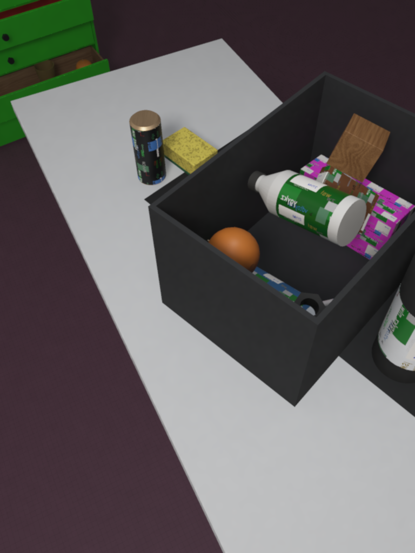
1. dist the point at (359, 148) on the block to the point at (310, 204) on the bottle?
~0.121 meters
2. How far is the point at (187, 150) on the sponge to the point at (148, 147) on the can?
~0.101 meters
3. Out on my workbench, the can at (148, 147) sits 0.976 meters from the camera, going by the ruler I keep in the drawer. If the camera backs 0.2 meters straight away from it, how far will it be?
1.176 meters
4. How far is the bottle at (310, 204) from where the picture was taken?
~0.761 meters
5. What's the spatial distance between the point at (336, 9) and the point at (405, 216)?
~2.755 meters
